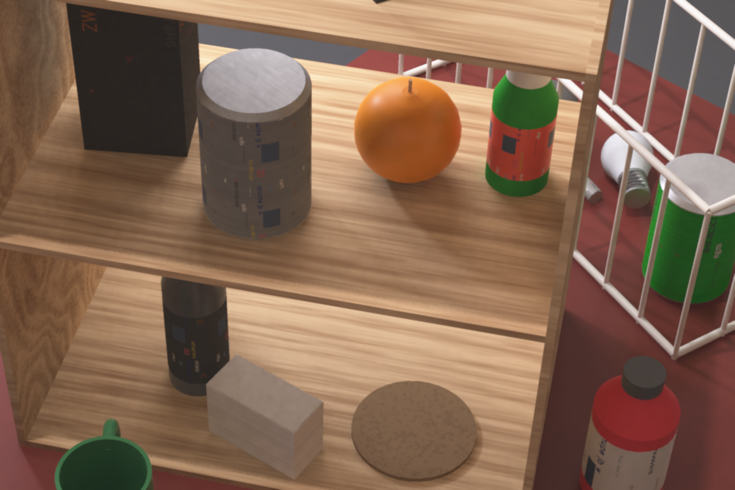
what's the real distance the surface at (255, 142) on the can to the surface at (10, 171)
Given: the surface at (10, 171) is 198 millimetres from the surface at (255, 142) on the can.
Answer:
198 millimetres.
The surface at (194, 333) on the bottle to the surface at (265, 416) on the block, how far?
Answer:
Roughly 91 millimetres.
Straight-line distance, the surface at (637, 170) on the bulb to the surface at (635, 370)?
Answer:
Roughly 346 millimetres.
